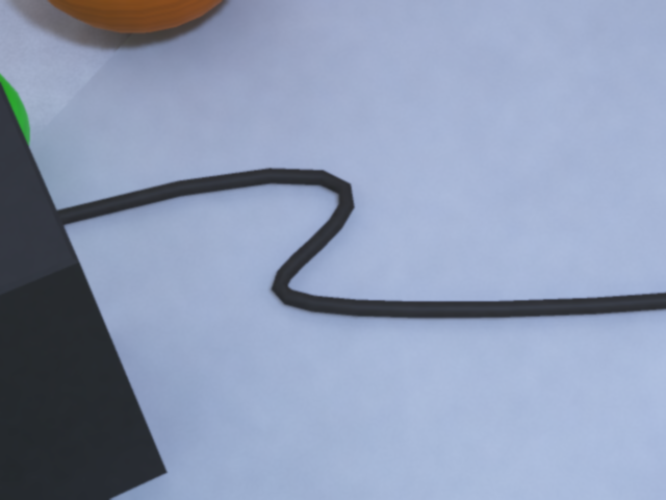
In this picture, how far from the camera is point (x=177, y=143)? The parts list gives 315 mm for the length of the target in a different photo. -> 319 mm.
